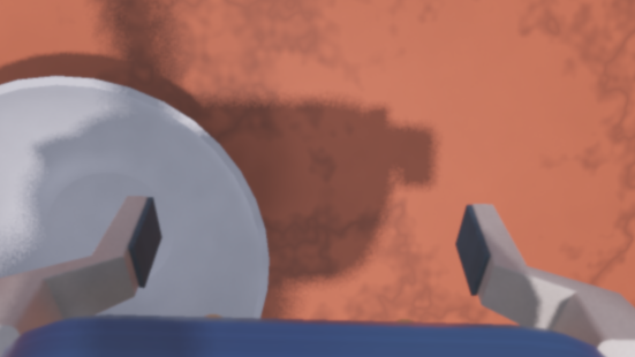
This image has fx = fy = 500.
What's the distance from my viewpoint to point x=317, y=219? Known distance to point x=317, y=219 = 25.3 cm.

25.3 cm

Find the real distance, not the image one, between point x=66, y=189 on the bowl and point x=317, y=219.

~12 cm

